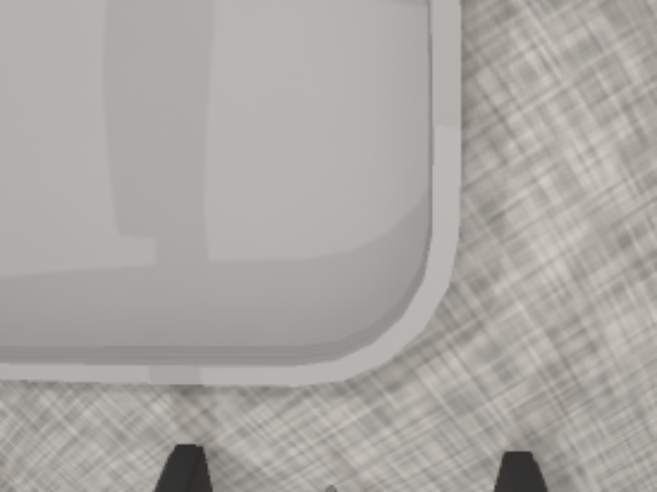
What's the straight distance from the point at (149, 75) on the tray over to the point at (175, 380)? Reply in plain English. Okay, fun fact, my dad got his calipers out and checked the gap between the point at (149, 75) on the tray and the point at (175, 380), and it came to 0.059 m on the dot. You said it's 0.059 m.
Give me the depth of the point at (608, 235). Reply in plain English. Depth: 0.09 m.
